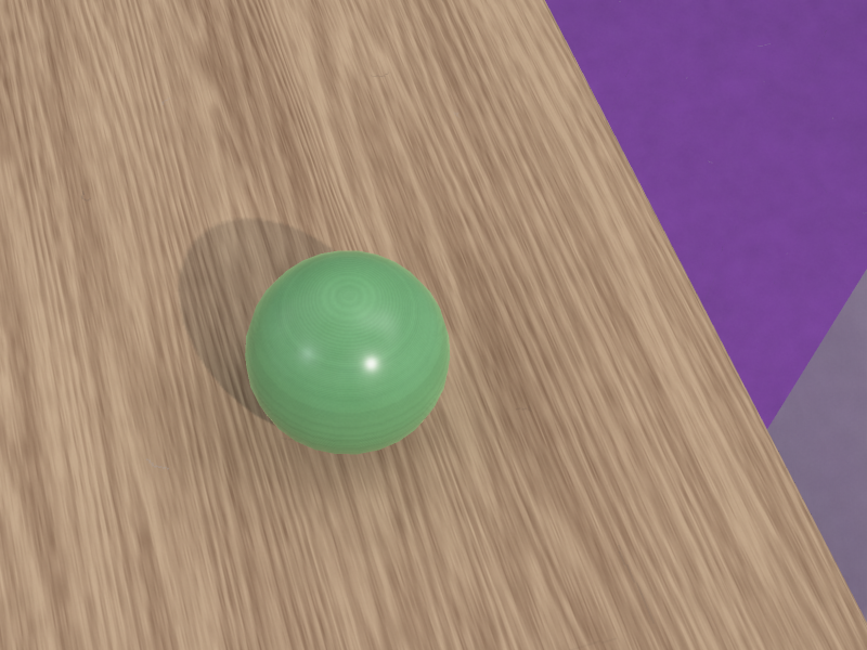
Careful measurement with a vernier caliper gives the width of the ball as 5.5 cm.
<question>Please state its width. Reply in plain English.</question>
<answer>No need to estimate: it's 5.5 cm.</answer>
